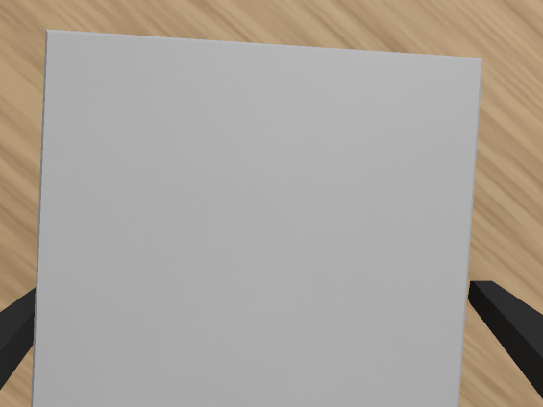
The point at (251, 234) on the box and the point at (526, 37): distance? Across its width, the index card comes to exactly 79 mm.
roughly 103 mm
